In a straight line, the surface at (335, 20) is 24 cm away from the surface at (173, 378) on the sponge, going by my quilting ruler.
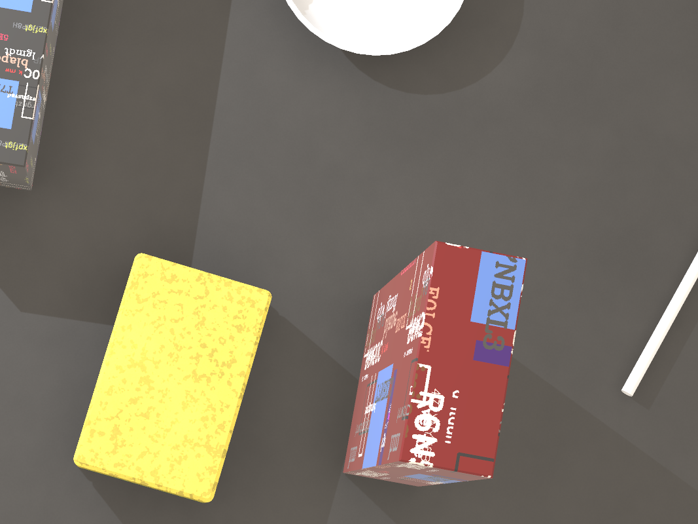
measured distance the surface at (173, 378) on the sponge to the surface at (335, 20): 24 cm
